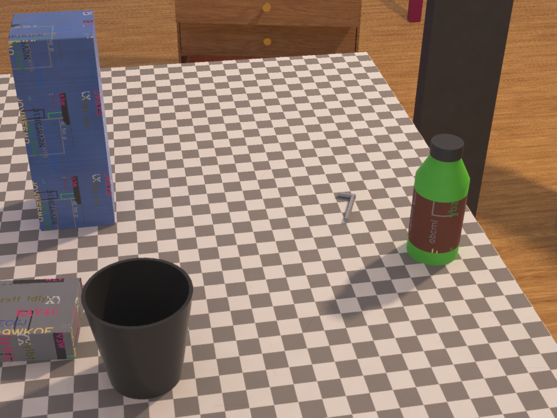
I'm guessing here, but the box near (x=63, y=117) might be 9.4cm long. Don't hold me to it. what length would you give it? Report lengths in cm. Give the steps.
Depth ≈ 82.8 cm
Edges: (48, 12), (73, 227)
Size in the image = √((73 - 48)² + (227 - 12)²) = 216 px
Focal length ≈ 840 px
Physical size = depth · size in the image / focal length = 82.8 · 216 / 840 = 21.3 cm
